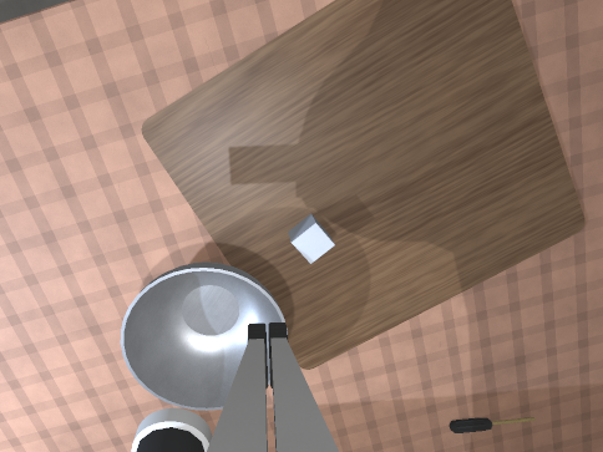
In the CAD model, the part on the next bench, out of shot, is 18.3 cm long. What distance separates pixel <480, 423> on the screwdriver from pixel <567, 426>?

About 12.5 cm.

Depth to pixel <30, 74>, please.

About 31.3 cm.

